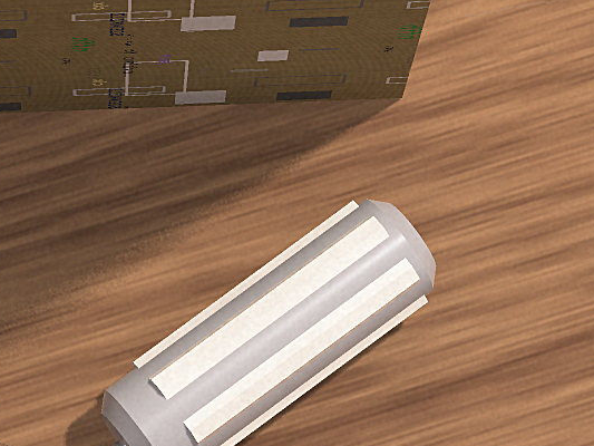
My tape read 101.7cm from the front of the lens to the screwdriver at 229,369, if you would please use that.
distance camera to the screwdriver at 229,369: 101.7cm
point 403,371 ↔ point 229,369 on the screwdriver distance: 4.7cm
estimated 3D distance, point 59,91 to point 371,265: 7.9cm
